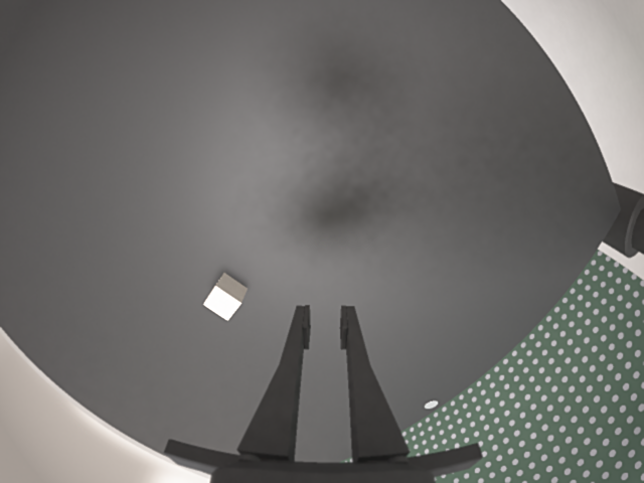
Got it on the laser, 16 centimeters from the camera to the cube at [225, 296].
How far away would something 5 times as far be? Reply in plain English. That would be 80 centimeters.
